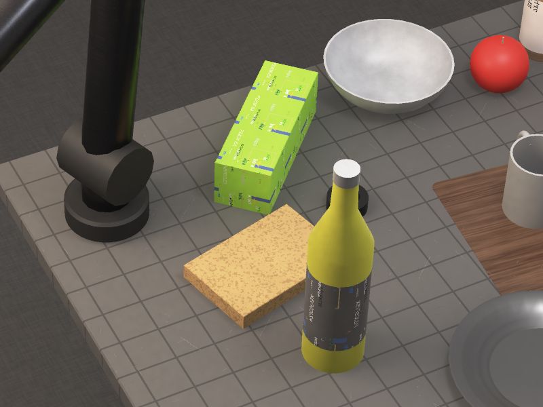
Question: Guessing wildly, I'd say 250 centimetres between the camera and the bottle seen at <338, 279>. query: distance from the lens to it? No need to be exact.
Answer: Approximately 227 centimetres.

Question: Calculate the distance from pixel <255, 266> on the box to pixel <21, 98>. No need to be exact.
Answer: Approximately 136 centimetres.

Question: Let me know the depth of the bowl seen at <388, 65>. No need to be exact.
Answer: Approximately 279 centimetres.

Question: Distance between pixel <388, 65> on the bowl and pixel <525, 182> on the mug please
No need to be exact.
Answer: Approximately 35 centimetres.

